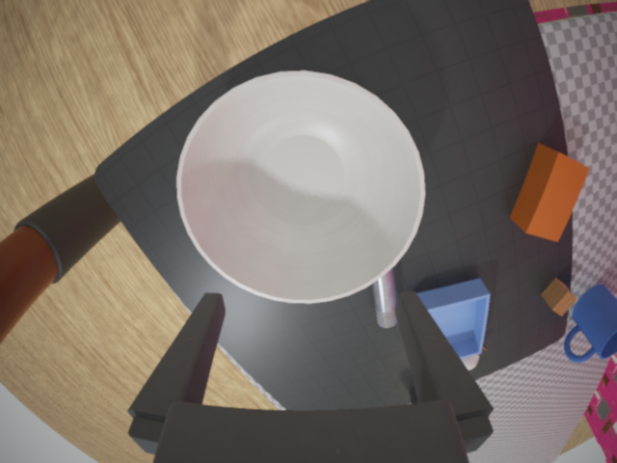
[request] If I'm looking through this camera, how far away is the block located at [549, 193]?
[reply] 21.2 centimetres.
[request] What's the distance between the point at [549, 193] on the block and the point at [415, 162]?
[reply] 14.3 centimetres.
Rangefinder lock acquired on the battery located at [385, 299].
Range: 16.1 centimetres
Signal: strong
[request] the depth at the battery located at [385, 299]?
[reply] 16.1 centimetres.
